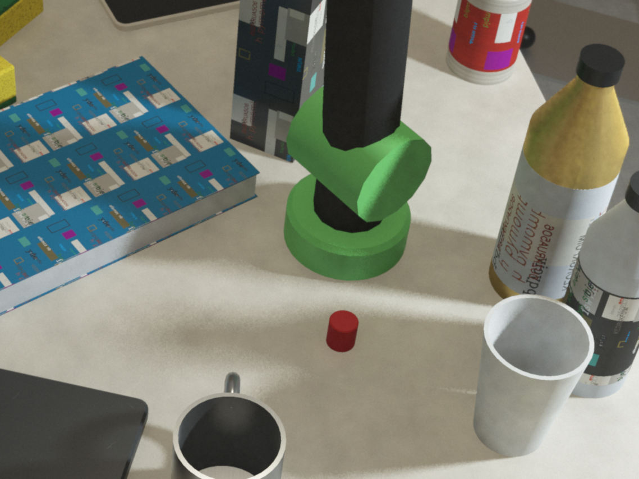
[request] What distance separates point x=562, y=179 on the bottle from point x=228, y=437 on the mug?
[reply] 28.7 cm.
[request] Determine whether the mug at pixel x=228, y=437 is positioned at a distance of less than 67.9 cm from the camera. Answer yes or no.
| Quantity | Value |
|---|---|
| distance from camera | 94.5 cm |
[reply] No.
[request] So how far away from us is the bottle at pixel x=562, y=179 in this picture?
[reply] 100.3 cm.
